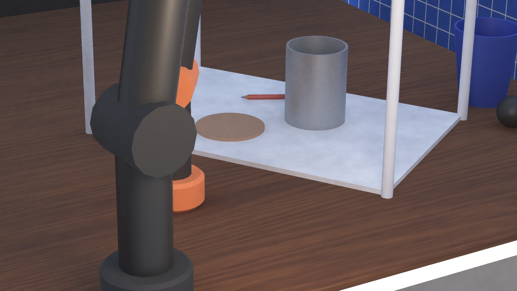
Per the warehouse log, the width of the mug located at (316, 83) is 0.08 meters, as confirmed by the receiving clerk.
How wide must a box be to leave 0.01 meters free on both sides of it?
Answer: Going by the figure you gave, it's 0.1 meters.
